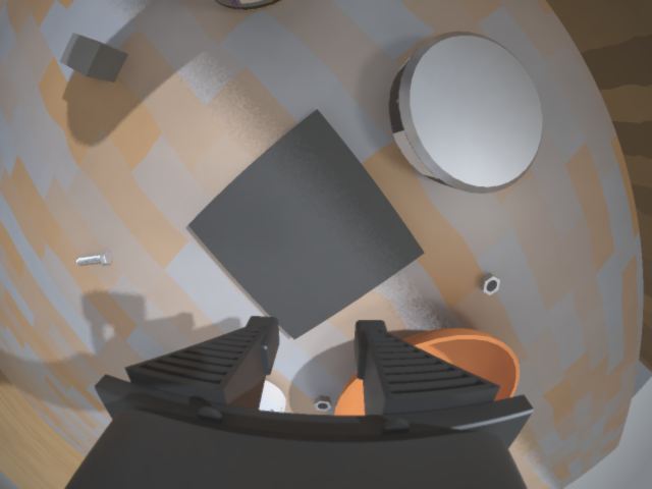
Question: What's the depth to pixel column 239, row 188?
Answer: 15.5 cm.

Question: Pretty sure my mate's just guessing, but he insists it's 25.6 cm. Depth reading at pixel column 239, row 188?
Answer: 15.5 cm.

